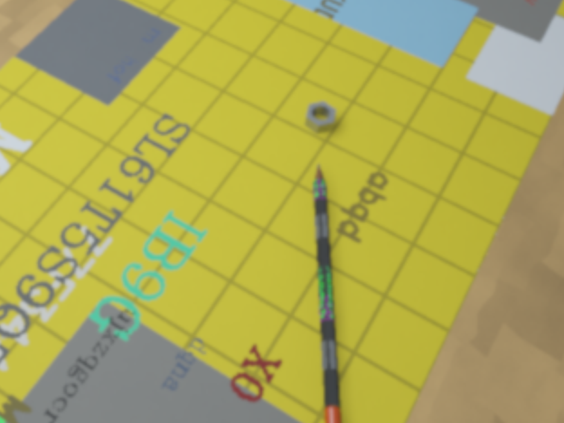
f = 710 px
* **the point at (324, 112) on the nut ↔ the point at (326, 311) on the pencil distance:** 5 inches
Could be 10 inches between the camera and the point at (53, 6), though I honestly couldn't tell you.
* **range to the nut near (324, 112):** 17 inches
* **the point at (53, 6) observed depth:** 18 inches
